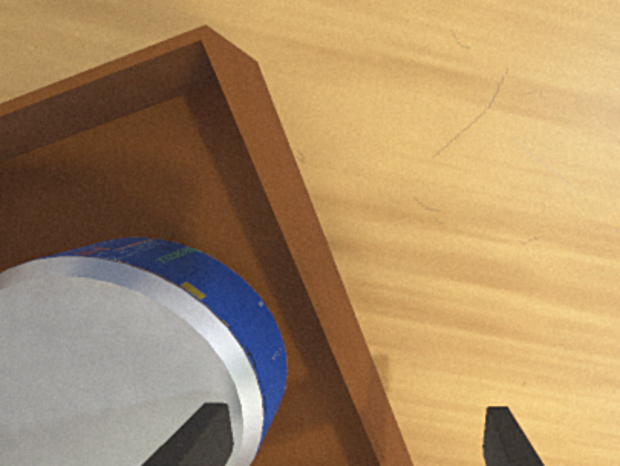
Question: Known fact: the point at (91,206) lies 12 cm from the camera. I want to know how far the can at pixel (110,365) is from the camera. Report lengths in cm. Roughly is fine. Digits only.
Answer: 9

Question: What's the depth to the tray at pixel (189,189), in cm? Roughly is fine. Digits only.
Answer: 11

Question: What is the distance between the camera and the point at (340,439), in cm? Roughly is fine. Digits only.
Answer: 12

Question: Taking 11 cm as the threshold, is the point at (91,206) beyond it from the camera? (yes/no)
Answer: Yes.

